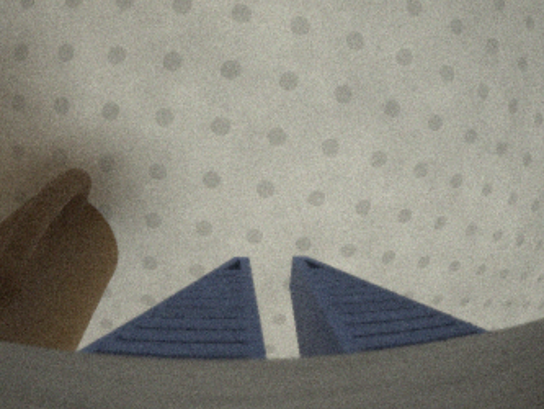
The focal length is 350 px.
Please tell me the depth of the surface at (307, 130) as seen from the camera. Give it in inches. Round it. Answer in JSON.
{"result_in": 6}
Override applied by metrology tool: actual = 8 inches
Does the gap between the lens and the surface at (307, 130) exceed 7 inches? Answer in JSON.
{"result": true}
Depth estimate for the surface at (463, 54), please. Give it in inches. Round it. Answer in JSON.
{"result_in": 8}
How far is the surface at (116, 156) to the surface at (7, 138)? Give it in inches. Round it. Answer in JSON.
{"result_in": 3}
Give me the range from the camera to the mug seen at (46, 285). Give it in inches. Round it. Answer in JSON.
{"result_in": 5}
